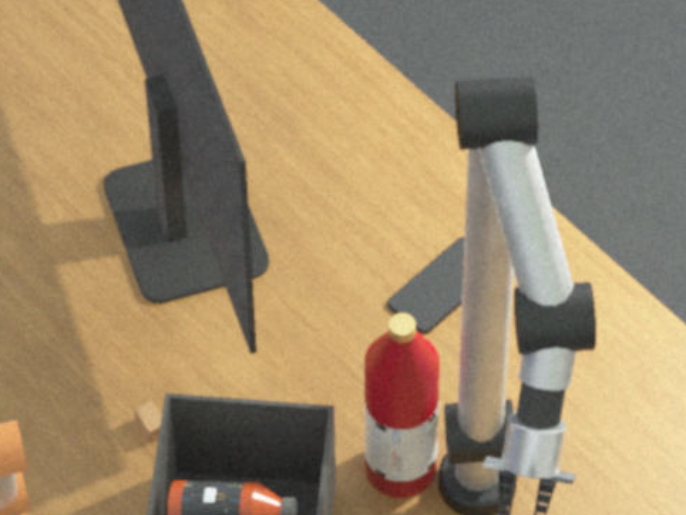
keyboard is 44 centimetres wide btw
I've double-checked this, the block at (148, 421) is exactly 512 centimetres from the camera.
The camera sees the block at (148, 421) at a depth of 512 centimetres.
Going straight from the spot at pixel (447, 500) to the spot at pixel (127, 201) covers 80 centimetres.
